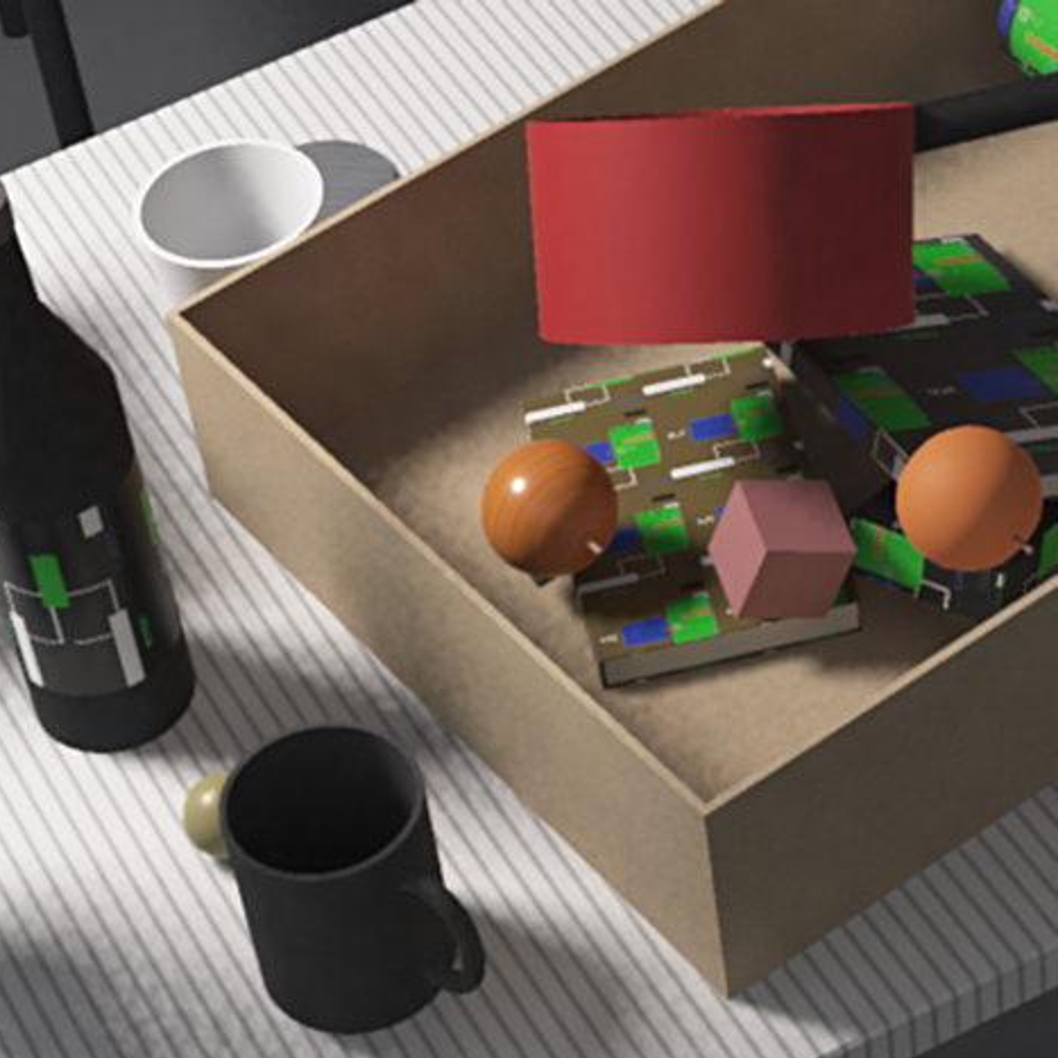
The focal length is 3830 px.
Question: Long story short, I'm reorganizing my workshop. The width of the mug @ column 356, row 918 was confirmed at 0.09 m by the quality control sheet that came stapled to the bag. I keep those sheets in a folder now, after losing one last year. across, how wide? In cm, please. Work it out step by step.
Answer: Physical size = 9.0 cm (as stated)
So the width is 9.0 cm.
